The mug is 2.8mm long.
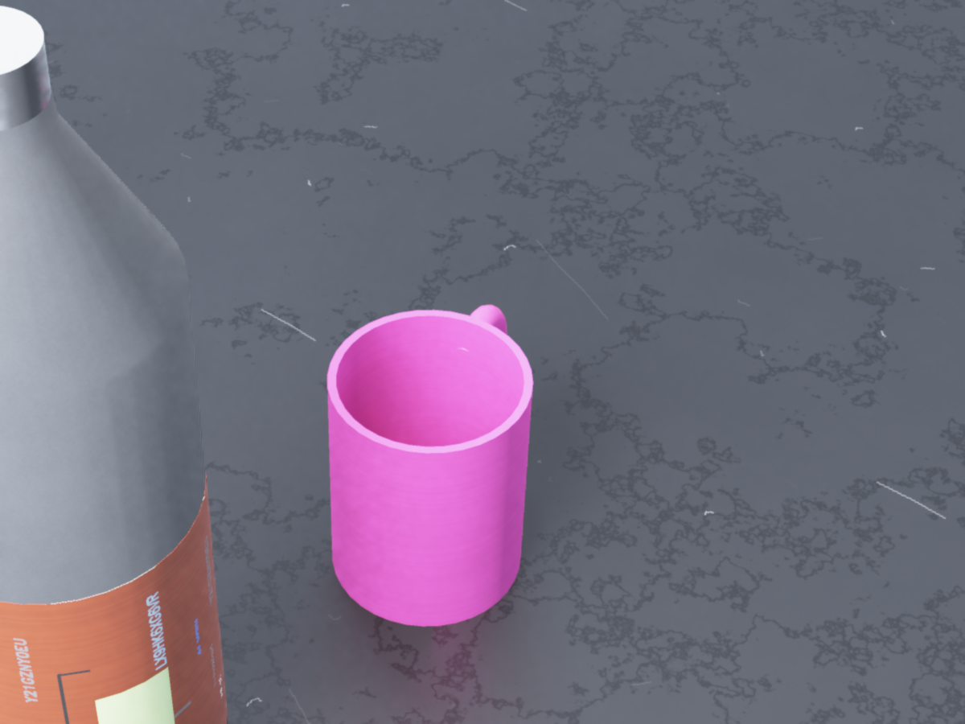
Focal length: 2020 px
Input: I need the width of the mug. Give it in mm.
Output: 71mm
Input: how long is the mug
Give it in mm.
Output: That 2.8mm doesn't fit this picture. I'd estimate 117mm.
